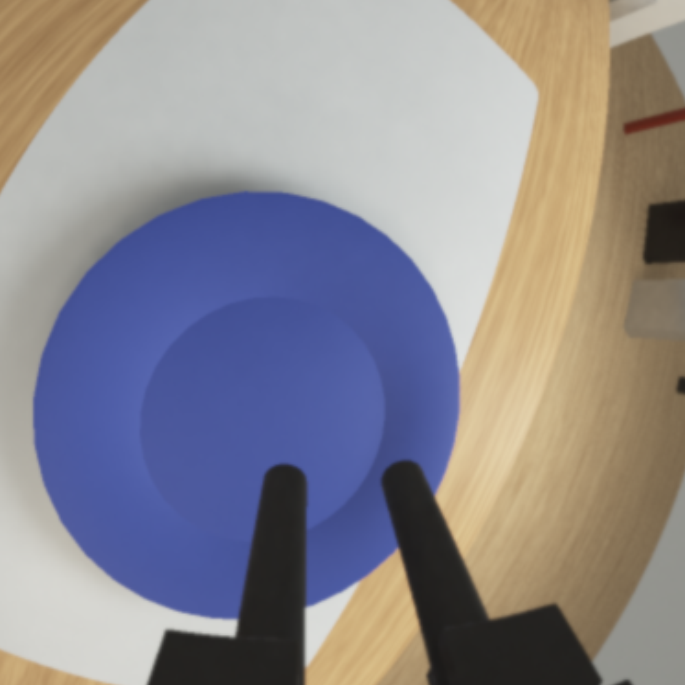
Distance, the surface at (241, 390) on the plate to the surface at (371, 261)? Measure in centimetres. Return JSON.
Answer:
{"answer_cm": 9}
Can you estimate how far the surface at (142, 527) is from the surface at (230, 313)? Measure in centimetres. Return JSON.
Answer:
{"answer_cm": 11.1}
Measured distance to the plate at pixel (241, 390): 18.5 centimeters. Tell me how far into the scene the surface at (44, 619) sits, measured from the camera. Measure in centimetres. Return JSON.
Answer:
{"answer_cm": 14.4}
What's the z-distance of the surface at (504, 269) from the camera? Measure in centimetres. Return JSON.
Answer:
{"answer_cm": 26.8}
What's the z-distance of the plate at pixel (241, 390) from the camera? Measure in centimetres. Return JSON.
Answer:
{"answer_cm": 18.5}
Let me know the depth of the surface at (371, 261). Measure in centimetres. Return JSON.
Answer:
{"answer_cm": 20.2}
